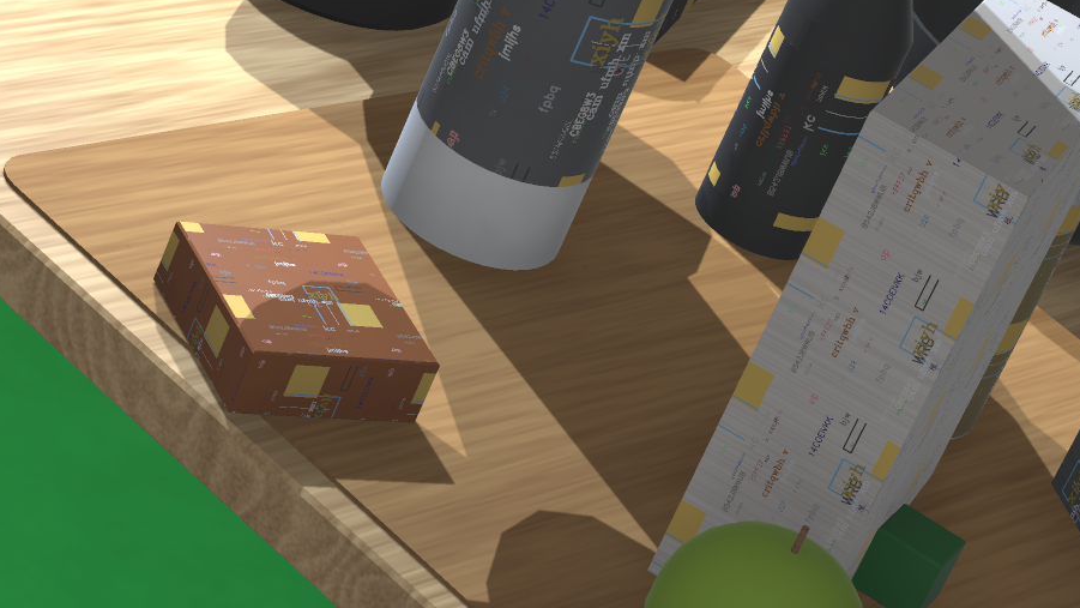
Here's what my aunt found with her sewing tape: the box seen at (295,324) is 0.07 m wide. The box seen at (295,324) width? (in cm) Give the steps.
Real size ~ 7.0 cm (your figure)
There's nothing to calculate: the width is 7.0 cm.
